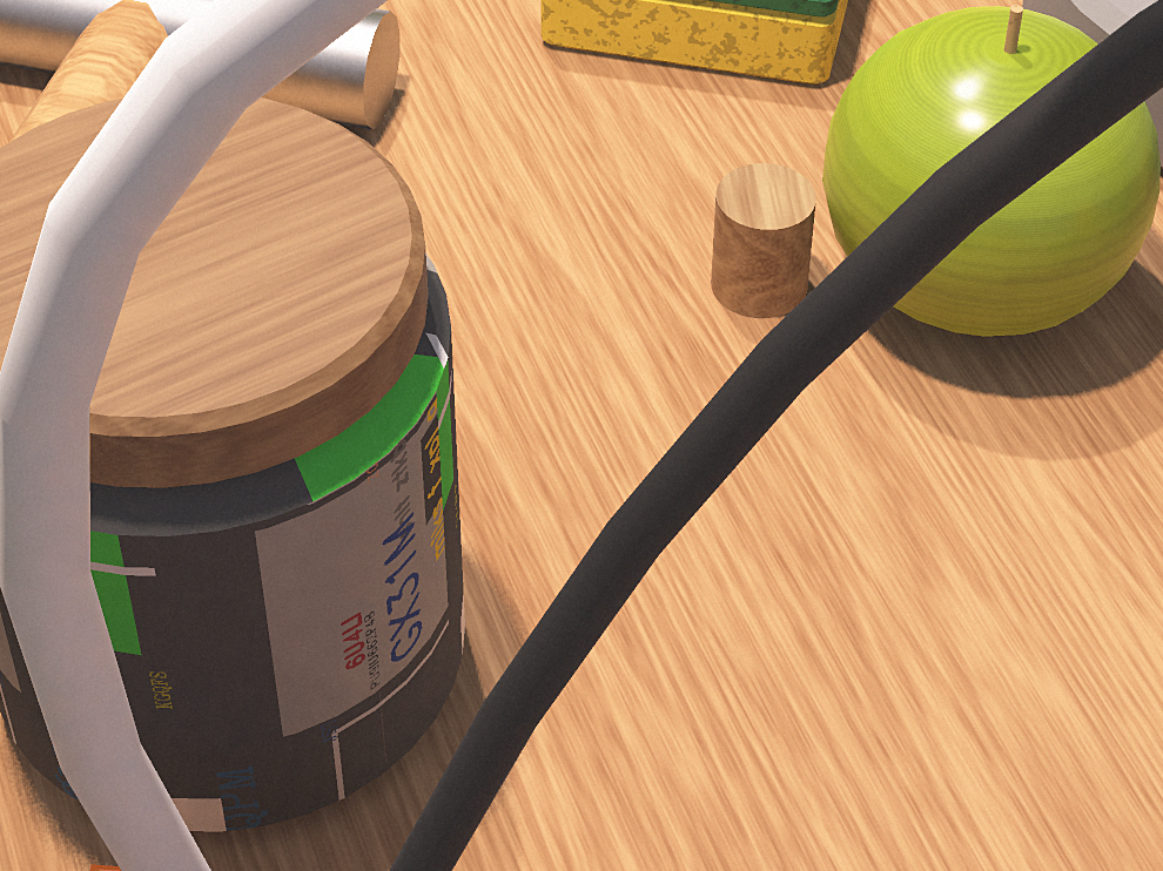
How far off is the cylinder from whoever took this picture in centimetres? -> 50.4 centimeters
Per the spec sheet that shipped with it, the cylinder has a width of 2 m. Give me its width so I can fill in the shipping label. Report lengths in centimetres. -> That 2 m doesn't fit this picture. I'd estimate 2 centimeters.
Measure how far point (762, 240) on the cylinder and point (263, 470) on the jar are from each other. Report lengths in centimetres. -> 16.3 centimeters
